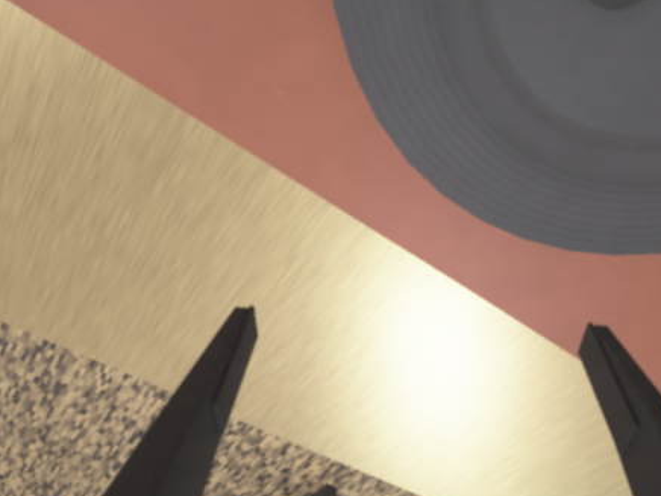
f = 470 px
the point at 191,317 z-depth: 249 millimetres
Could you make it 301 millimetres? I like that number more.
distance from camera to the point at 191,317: 249 millimetres
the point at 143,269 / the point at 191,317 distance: 35 millimetres
